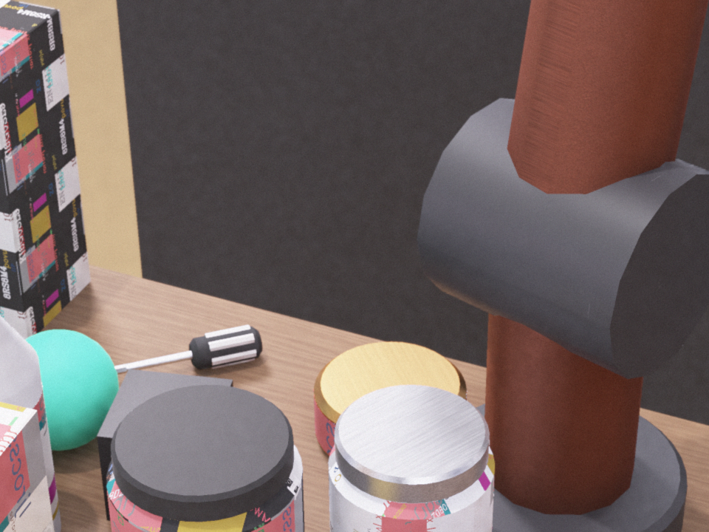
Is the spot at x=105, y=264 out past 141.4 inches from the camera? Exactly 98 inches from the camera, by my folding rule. no
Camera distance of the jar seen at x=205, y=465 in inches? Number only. 27
